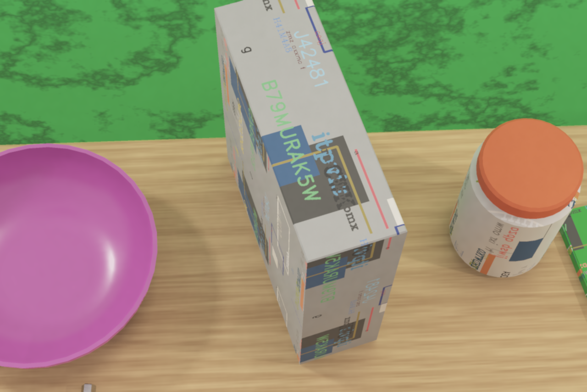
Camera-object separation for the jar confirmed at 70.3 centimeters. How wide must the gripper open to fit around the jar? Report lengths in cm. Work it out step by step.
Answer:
Distance from the camera = 70.3 cm (as stated)
Edges: (464, 179), (566, 217)
Size in pixels = √((566 - 464)² + (217 - 179)²) = 109 px
Focal length ≈ 1070 px
Physical size = distance from the camera · size in pixels / focal length = 70.3 · 109 / 1070 = 7.2 cm
